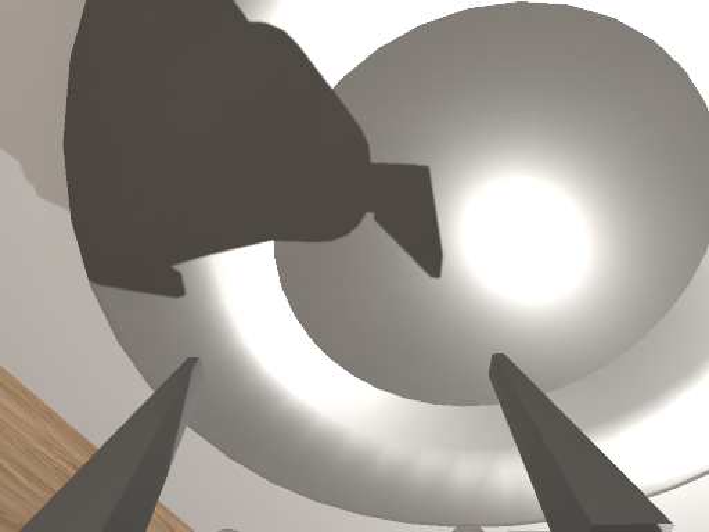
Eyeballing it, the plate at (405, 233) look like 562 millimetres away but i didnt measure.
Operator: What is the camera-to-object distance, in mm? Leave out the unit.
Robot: 129
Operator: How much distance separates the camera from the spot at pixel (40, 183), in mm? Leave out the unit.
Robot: 130
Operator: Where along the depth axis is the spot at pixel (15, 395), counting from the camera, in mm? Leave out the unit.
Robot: 1480
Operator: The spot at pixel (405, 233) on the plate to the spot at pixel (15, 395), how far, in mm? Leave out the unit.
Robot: 1891
